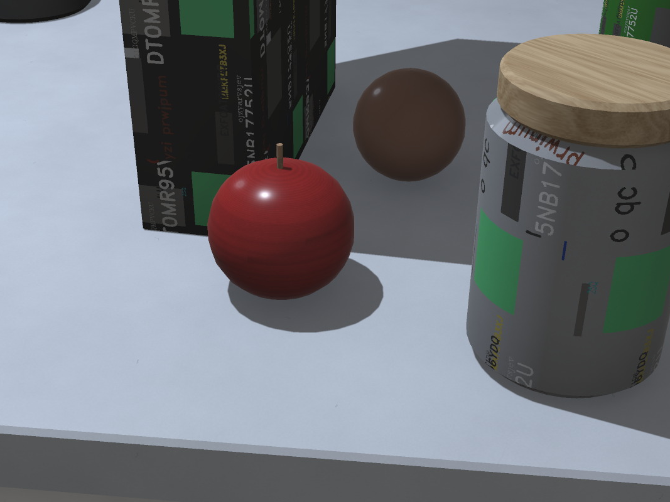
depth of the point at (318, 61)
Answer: The depth of the point at (318, 61) is 555 millimeters.
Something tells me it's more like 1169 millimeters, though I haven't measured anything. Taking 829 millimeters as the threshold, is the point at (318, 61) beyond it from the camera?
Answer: No
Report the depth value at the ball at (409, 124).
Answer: The z-distance from the camera to the ball at (409, 124) is 473 millimeters.
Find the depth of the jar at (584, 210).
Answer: The jar at (584, 210) has a depth from the camera of 317 millimeters.
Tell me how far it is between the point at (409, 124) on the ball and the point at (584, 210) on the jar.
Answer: The point at (409, 124) on the ball and the point at (584, 210) on the jar are 169 millimeters apart.
